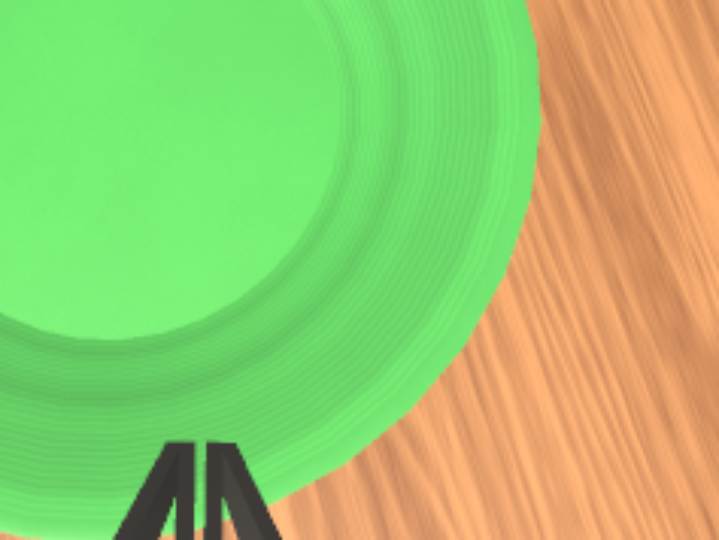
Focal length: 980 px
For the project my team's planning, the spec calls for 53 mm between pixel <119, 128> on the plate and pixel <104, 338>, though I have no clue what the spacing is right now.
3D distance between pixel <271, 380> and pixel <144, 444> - 24 mm
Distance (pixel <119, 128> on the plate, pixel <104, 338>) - 41 mm
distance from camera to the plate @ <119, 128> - 186 mm
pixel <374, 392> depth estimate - 166 mm
